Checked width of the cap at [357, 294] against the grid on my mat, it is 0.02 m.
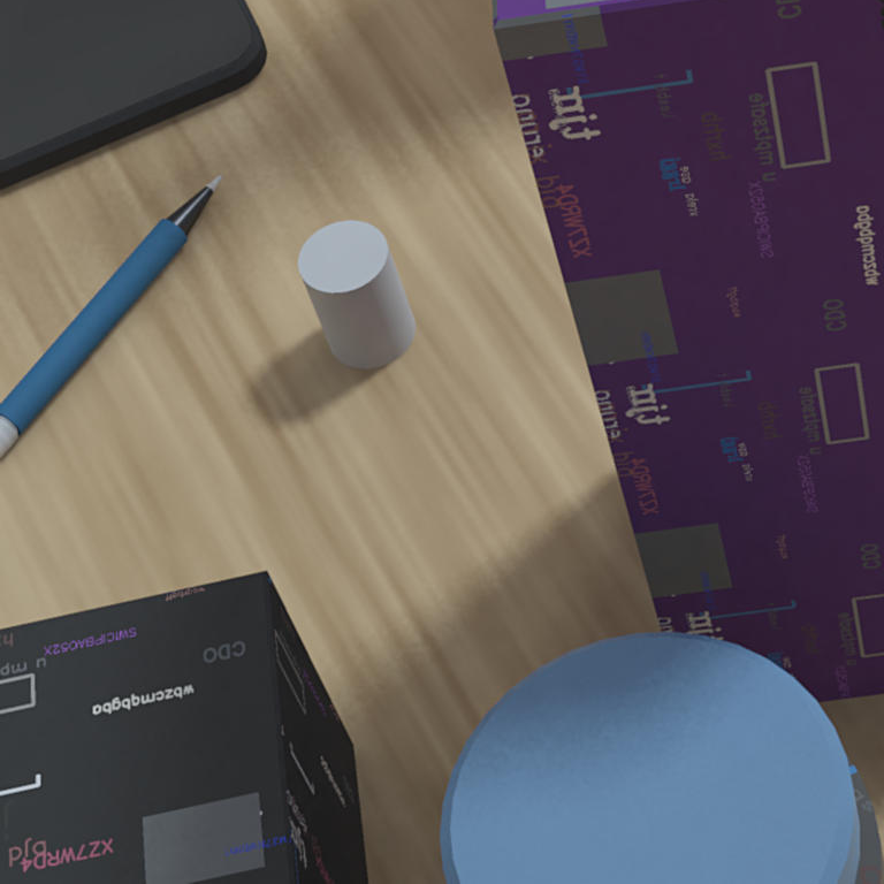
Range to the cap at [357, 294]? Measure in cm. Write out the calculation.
True size = 2.0 cm (from the question)
Edges: (315, 311), (398, 278)
Apparent size = √((398 − 315)² + (311 − 278)²) = 89 px
Focal length ≈ 2670 px
Depth = focal length × true size / apparent size = 2670 × 2.0 / 89 = 60.0 cm
